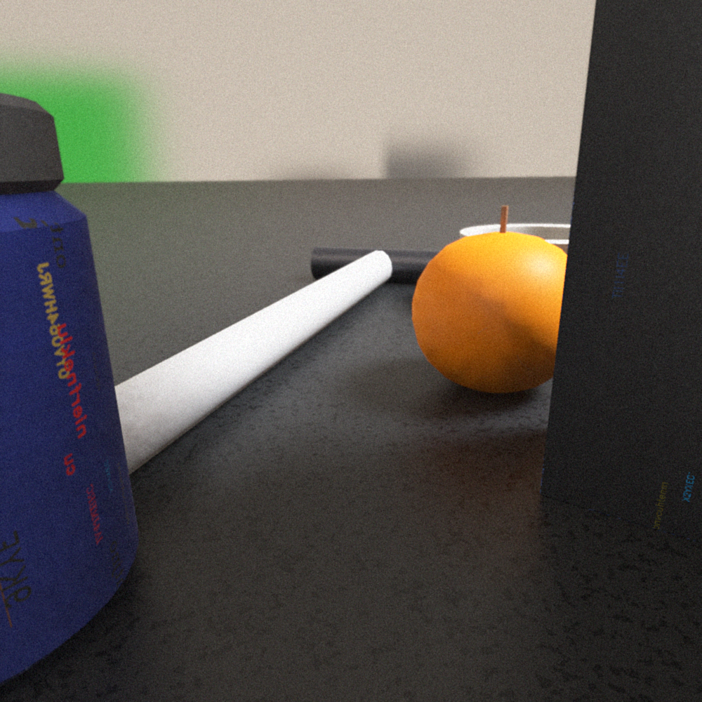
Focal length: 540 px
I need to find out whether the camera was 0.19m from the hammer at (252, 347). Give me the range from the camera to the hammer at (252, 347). The camera is 0.219m from the hammer at (252, 347).
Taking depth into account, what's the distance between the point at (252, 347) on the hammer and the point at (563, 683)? Somewhere around 0.157m.
